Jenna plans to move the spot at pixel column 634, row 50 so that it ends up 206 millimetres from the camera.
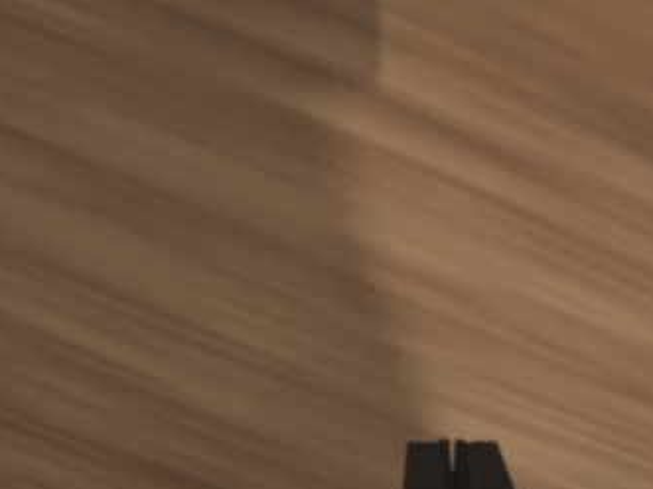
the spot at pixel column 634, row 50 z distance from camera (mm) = 150
